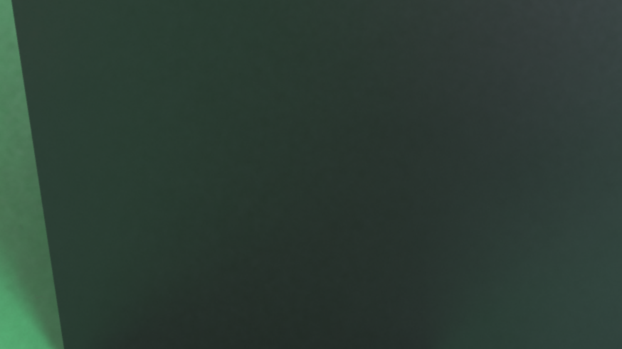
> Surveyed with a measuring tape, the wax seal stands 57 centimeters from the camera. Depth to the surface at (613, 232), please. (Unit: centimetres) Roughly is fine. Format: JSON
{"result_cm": 47}
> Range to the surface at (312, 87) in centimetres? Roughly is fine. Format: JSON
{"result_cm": 42}
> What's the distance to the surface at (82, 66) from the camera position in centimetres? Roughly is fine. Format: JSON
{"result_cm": 42}
